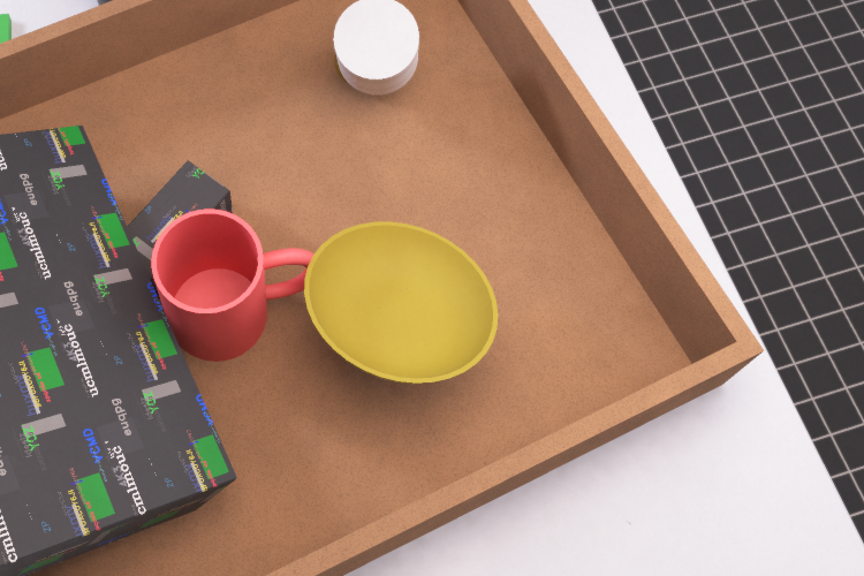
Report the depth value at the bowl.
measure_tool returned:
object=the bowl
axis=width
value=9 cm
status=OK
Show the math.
Actual span ≈ 9.0 cm (as stated)
Edges: (313, 259), (489, 347)
Apparent span = √((489 − 313)² + (347 − 259)²) = 197 px
Focal length ≈ 1150 px
Depth = focal length × actual span / apparent span = 1150 × 9.0 / 197 = 52.5 cm
